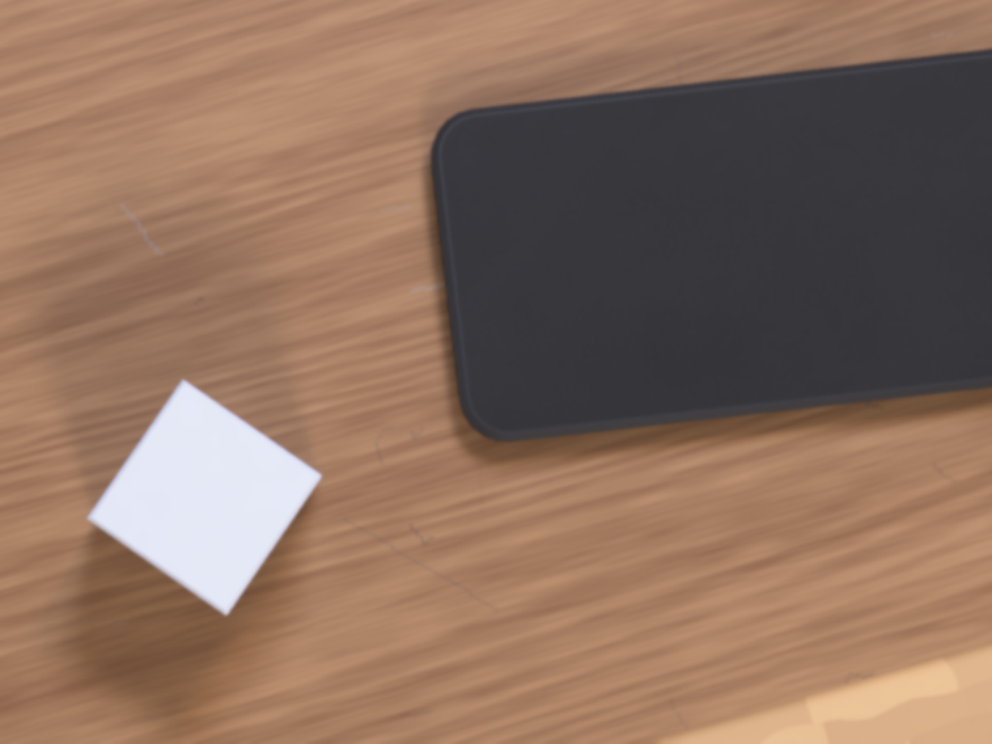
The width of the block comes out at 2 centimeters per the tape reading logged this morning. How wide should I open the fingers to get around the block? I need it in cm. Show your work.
True size = 2.0 cm (as stated)
Answer: 2.0 cm
